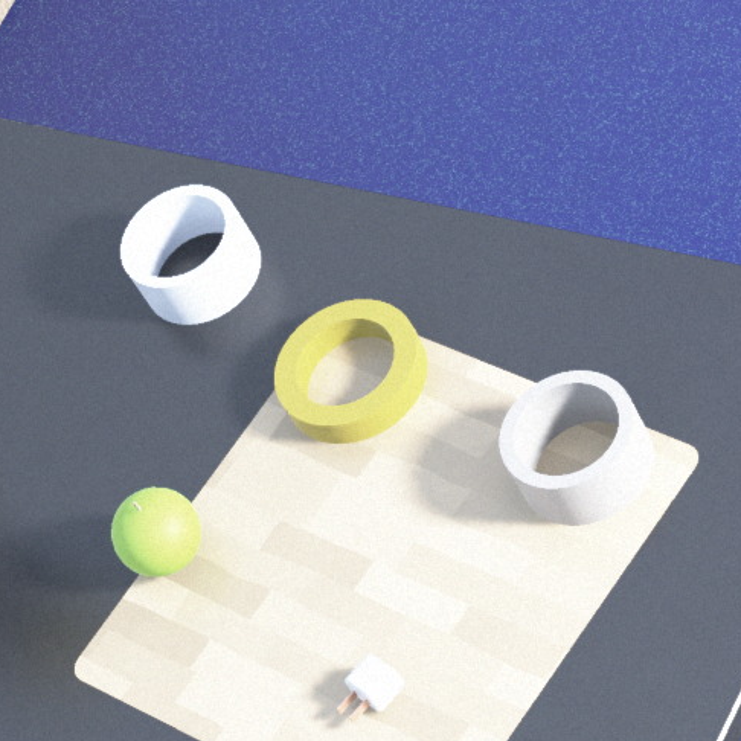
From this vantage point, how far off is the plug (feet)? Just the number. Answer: 8.1
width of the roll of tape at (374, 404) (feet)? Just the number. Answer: 0.4
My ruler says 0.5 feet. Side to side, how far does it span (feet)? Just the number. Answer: 0.5
